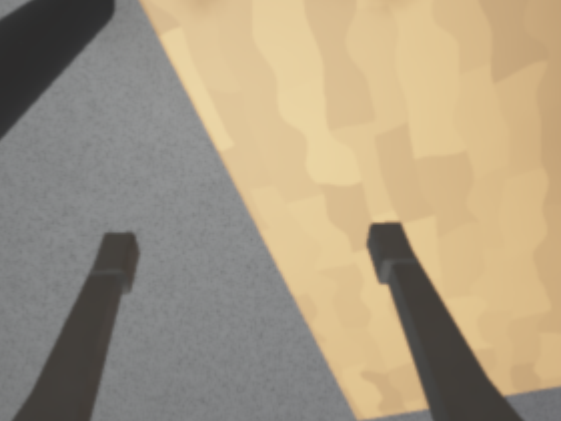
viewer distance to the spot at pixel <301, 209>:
27 centimetres.
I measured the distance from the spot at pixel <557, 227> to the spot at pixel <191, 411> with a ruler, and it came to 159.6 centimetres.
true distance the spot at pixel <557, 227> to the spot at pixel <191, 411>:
159.6 centimetres.
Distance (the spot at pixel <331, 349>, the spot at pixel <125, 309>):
104.4 centimetres.
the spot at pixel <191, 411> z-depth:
161.5 centimetres.
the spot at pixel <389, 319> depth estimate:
33.5 centimetres.
